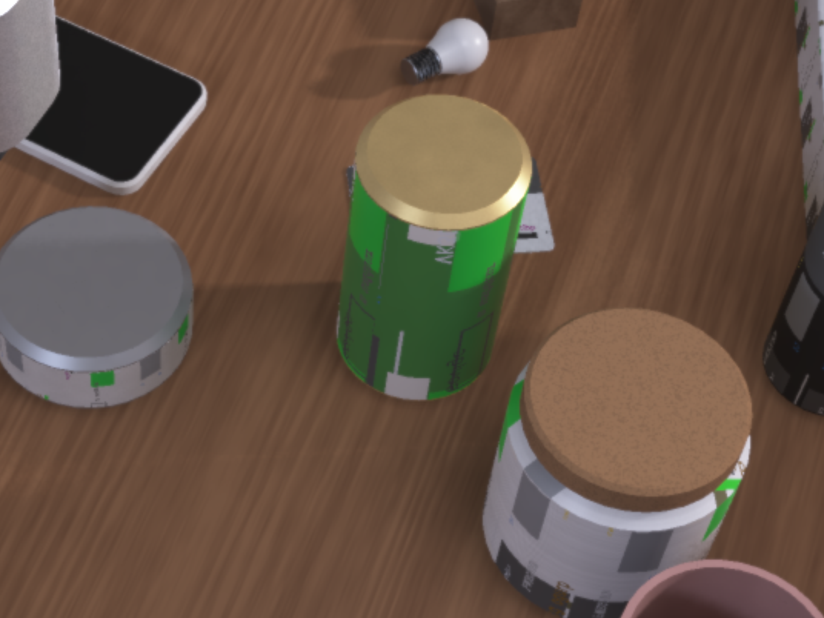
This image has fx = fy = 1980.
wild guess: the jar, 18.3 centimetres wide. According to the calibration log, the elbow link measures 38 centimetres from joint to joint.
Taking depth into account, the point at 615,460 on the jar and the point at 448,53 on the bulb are 28.1 centimetres apart.
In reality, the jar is 8.4 centimetres wide.
